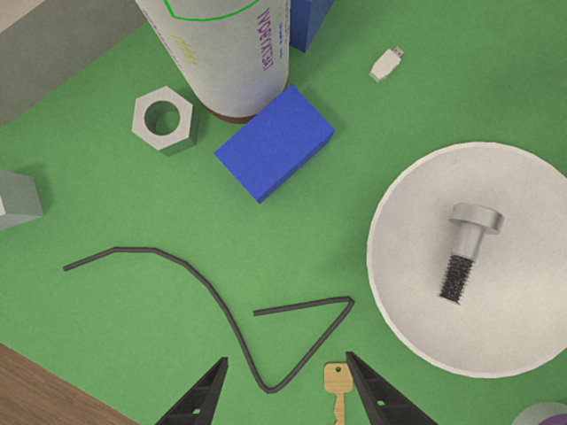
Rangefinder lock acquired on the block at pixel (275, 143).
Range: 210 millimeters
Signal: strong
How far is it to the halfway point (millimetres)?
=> 105
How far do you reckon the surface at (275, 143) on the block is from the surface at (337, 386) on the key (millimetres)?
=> 169
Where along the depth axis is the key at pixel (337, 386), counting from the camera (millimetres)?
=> 227
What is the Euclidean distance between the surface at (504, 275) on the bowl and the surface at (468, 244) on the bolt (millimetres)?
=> 48
